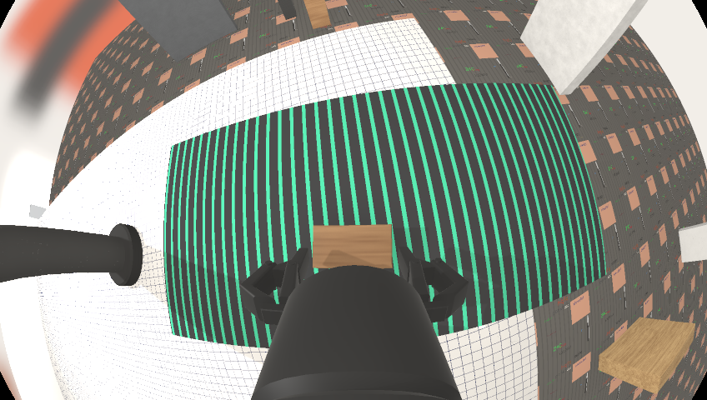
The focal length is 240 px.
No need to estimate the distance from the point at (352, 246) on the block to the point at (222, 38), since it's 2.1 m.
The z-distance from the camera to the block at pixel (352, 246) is 0.188 m.
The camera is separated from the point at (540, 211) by 0.2 m.
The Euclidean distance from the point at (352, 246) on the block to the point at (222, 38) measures 2.1 m.
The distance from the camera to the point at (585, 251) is 0.181 m.
